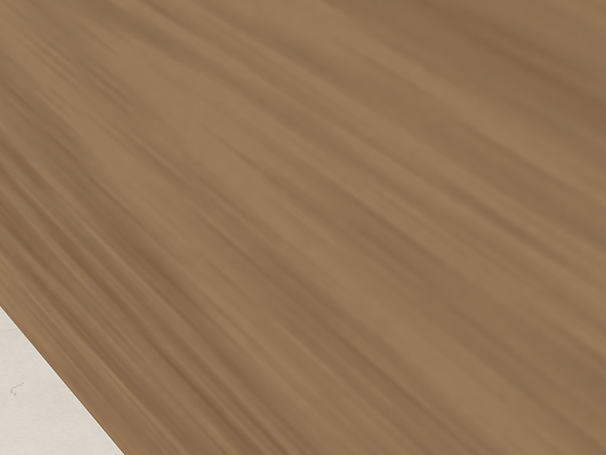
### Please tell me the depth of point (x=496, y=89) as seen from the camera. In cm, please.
14.4 centimetres

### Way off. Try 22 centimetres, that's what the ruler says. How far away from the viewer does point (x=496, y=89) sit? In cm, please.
22 centimetres

